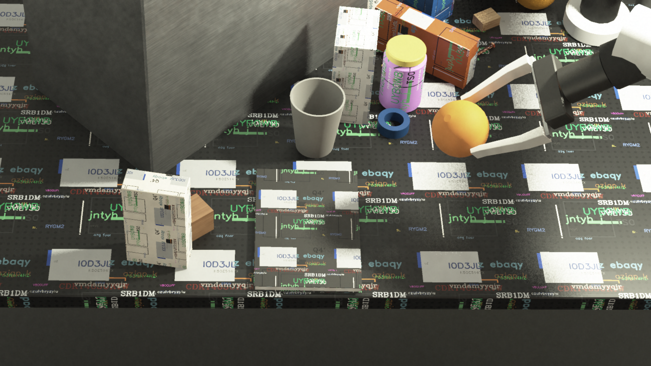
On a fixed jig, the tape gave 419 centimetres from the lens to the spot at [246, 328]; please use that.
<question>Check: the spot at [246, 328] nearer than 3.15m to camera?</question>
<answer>no</answer>
